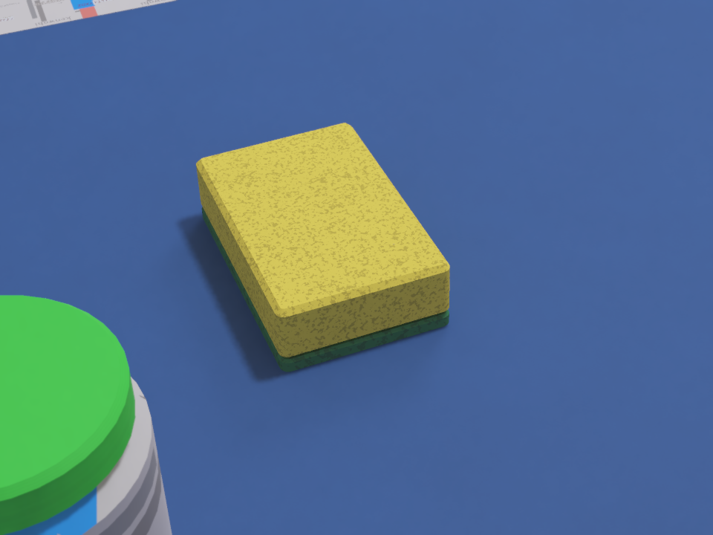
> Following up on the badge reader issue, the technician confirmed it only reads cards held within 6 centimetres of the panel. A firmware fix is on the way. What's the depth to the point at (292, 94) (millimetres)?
624
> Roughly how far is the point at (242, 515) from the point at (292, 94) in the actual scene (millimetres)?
238
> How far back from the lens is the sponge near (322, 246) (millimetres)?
497
